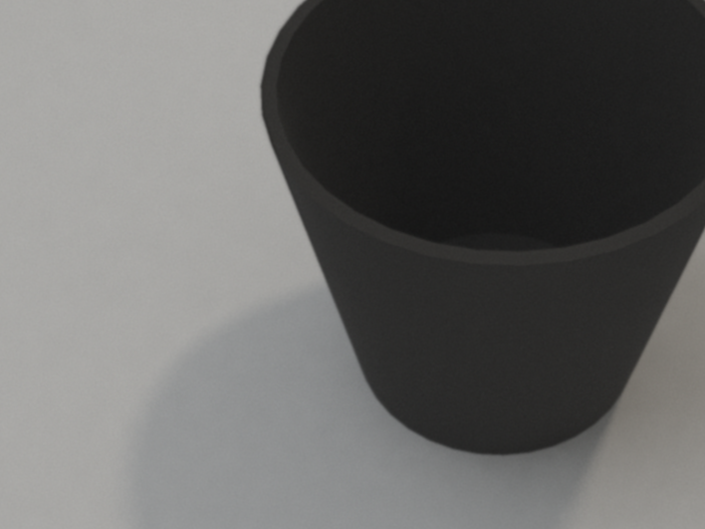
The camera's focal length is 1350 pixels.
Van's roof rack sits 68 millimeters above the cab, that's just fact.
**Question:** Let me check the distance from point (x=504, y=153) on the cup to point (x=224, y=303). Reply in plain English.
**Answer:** The straight-line distance between point (x=504, y=153) on the cup and point (x=224, y=303) is 74 millimeters.

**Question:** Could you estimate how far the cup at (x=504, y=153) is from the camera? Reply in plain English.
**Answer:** The z-distance from the camera to the cup at (x=504, y=153) is 307 millimeters.

